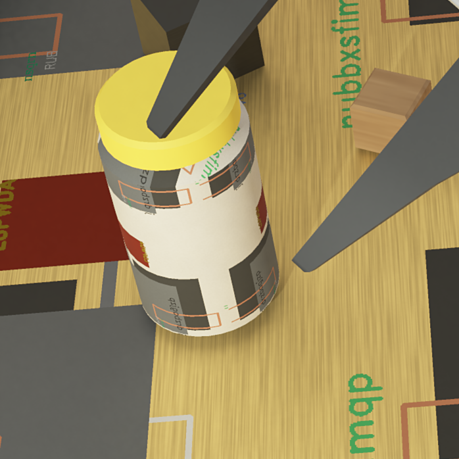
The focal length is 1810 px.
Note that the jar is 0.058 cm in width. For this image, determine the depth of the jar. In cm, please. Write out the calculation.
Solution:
0.058 cm can't be right, so I'll go by the picture.
Physical span ≈ 5.8 cm
Edges: (116, 213), (259, 173)
Span in the image = √((259 − 116)² + (213 − 173)²) = 148 px
Distance from the camera = focal length × physical span ÷ span in the image = 1810 × 5.8 ÷ 148 = 70.9 cm
